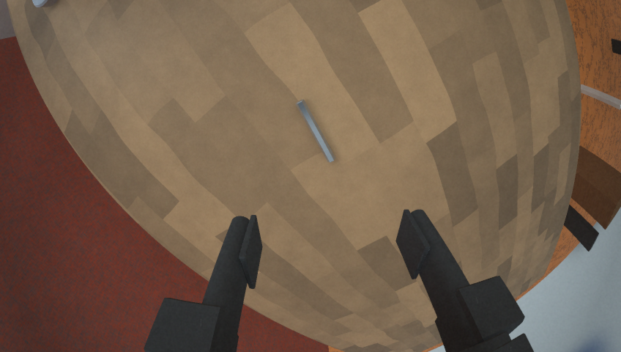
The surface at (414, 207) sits 251 mm from the camera.
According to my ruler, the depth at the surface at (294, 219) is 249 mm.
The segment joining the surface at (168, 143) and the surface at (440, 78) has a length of 271 mm.
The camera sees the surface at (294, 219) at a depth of 249 mm.
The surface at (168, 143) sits 198 mm from the camera.
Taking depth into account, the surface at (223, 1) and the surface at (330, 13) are 89 mm apart.
